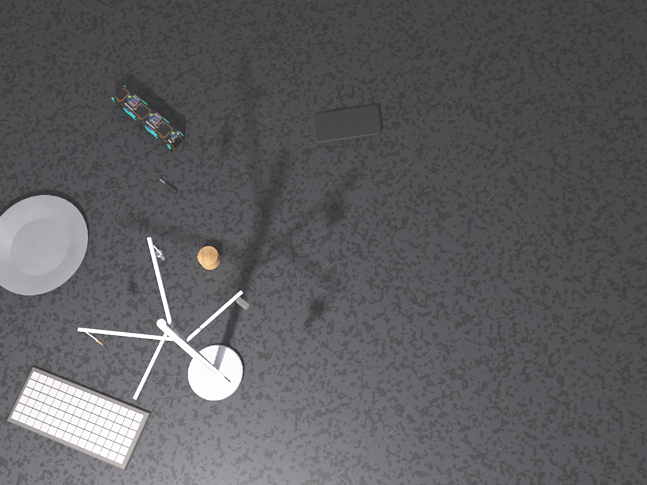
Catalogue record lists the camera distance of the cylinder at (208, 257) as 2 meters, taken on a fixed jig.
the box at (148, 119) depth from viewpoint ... 2.1 meters
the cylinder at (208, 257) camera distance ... 2 meters
